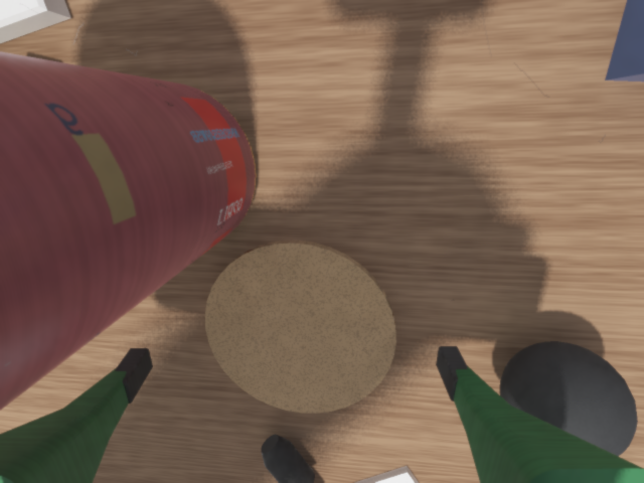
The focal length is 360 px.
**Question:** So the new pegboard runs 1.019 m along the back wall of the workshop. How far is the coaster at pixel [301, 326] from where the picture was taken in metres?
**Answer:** 0.165

